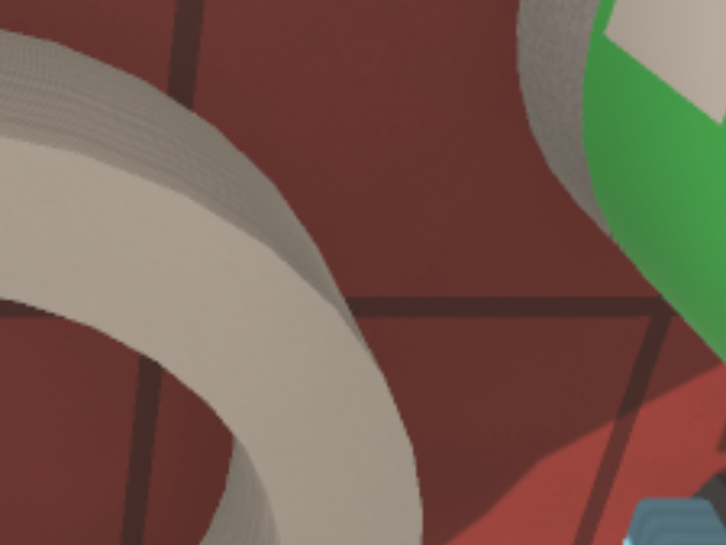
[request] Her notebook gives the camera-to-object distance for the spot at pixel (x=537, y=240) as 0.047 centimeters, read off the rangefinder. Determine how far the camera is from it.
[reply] I think there's been a mix-up: it looks like 14 centimeters, not 0.047 centimeters.
